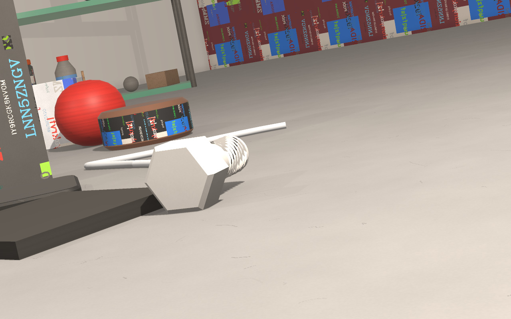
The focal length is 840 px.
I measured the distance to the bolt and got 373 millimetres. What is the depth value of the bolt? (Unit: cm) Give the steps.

Distance from the camera = 37.3 cm (from the question)
No estimate is needed, so the answer is 37.3 cm.
